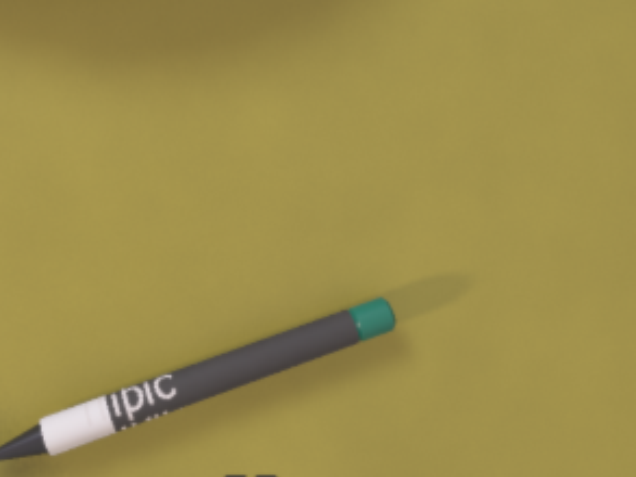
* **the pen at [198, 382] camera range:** 18 cm
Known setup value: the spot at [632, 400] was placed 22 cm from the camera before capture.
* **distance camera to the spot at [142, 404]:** 18 cm
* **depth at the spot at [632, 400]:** 22 cm
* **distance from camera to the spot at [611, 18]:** 20 cm
